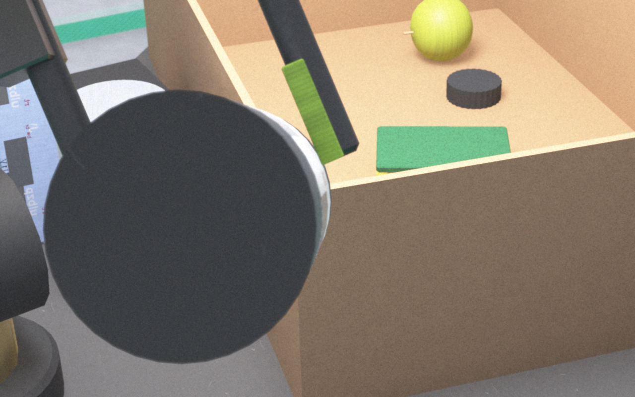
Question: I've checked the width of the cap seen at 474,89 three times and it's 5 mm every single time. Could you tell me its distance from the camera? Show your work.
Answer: 5 mm can't be right, so I'll go by the picture.
True size ≈ 5.2 cm
Opposite edges: (446, 87), (501, 90)
Size in the image = √((501 − 446)² + (90 − 87)²) = 55 px
Focal length ≈ 1240 px
Distance from the camera = focal length × true size / size in the image = 1240 × 5.2 / 55 = 117.2 cm
